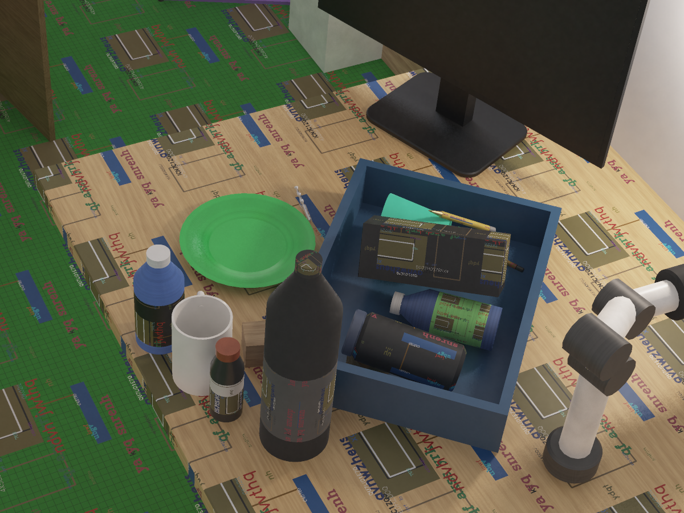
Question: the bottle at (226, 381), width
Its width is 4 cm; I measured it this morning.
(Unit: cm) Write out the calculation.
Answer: Real size = 4.0 cm (from the question)
Answer: 4.0 cm
